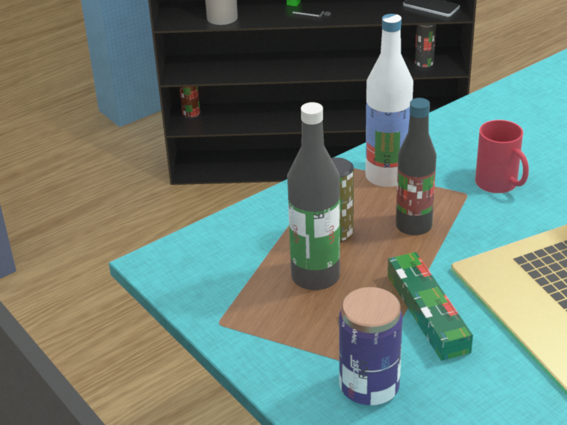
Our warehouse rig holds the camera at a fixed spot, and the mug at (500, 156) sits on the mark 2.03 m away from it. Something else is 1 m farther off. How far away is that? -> That would be 3.03 m.
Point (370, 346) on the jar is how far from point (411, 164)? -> Measured point to point, point (370, 346) on the jar and point (411, 164) are 0.44 m apart.
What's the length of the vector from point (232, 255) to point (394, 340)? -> A string stretched from point (232, 255) to point (394, 340) would measure 0.47 m.
